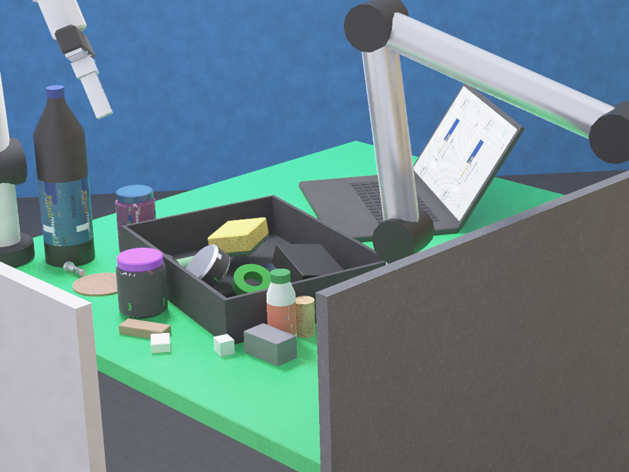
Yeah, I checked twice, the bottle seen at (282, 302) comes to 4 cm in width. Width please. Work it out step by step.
Actual span = 4.0 cm (given)
No estimate is needed, so the answer is 4.0 cm.
